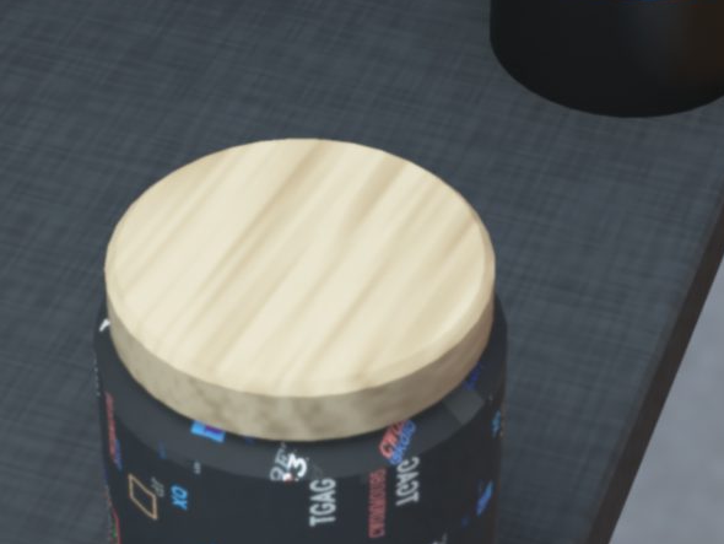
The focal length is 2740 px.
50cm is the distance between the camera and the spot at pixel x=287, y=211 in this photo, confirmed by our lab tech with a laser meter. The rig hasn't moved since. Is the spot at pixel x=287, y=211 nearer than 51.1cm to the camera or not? Yes.
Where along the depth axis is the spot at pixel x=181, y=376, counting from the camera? That's 47.2cm.
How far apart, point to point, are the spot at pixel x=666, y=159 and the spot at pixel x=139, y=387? I get 24.6cm.
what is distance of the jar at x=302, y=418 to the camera The camera is 47cm from the jar at x=302, y=418.
